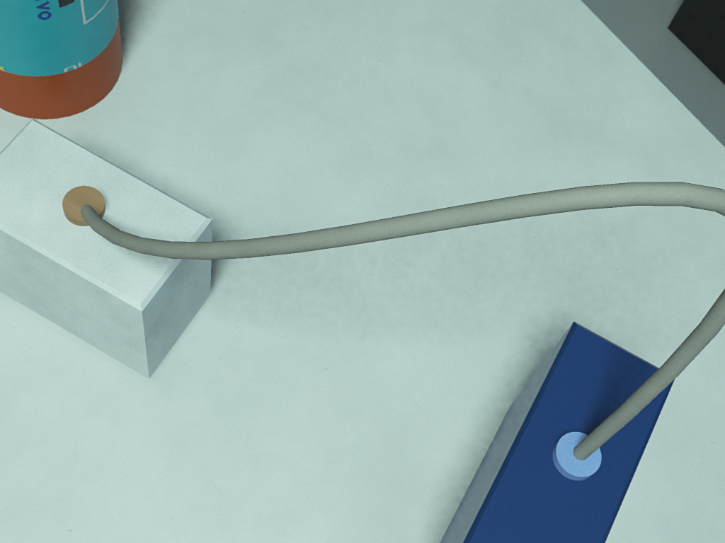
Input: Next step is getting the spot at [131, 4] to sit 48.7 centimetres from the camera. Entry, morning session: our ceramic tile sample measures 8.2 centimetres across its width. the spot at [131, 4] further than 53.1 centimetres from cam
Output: Yes
